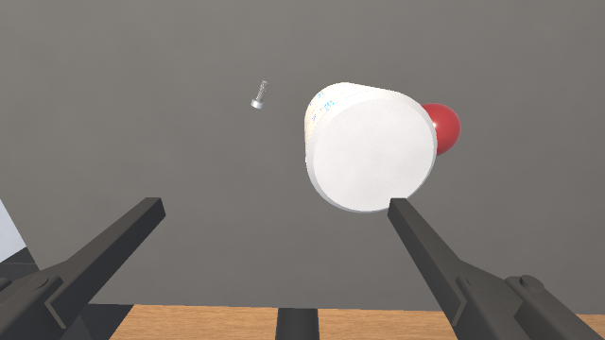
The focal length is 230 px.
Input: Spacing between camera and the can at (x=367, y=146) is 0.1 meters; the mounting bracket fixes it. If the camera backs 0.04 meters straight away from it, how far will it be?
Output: 0.14 meters
